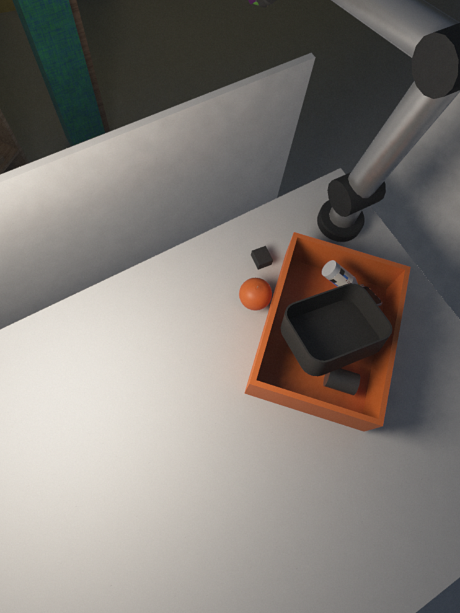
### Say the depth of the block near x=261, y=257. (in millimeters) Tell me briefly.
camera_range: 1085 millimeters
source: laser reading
The block near x=261, y=257 has a depth from the camera of 1085 millimeters.

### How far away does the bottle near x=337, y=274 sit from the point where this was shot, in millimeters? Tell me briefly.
The distance from the camera to the bottle near x=337, y=274 is 981 millimeters.

